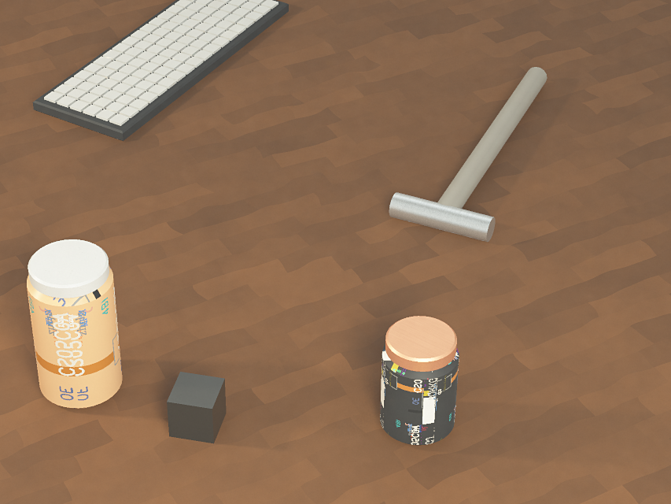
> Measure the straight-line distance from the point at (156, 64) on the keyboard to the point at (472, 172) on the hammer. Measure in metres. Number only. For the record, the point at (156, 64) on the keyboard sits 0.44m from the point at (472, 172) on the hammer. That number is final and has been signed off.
0.44
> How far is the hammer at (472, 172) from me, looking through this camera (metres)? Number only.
1.83
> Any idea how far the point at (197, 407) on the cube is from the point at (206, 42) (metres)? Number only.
0.7
